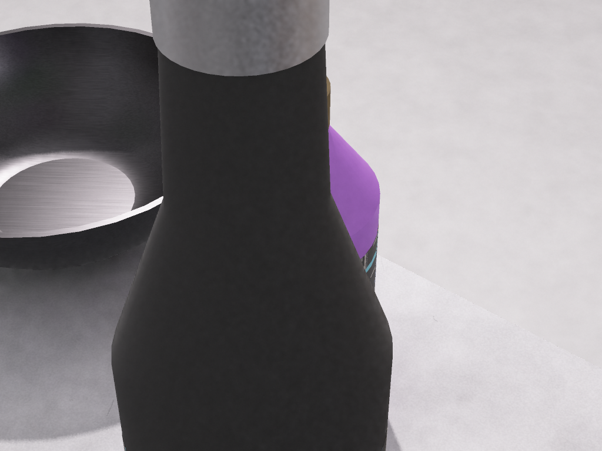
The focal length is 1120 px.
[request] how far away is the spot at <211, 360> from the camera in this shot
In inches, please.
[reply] 8.3
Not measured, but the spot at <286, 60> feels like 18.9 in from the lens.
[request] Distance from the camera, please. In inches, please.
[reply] 7.1
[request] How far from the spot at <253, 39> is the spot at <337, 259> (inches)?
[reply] 2.1
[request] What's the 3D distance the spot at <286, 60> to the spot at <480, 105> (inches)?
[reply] 59.4
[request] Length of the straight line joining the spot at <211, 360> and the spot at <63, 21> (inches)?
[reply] 67.5
